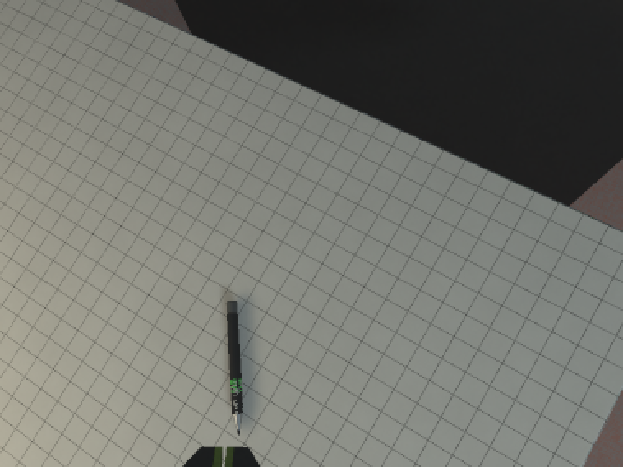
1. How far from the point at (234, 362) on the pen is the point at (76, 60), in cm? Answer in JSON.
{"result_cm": 31.4}
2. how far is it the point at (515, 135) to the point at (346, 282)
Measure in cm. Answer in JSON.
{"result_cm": 63.7}
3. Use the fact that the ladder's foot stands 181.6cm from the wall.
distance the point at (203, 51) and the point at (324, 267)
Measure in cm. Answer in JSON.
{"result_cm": 22.1}
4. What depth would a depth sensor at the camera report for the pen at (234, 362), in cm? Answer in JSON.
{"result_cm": 40.4}
